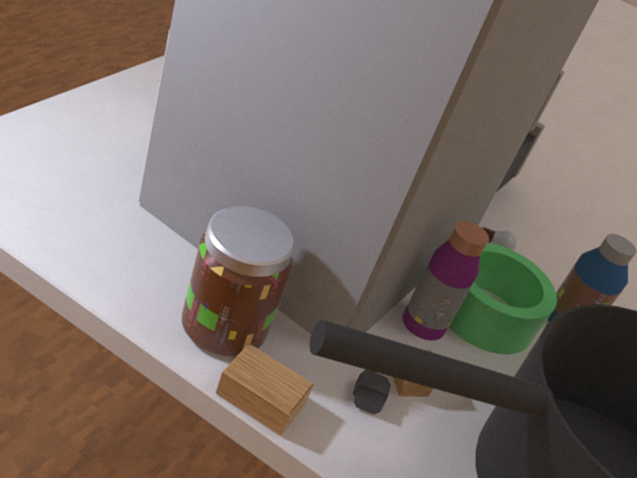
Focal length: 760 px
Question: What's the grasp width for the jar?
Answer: Maybe 2.7 inches.

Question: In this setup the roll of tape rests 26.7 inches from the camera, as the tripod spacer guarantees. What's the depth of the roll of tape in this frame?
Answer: I'll go with the given 26.7 inches.

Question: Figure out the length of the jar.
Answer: It's 4.6 inches long.

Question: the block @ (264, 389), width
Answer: 2.4 inches

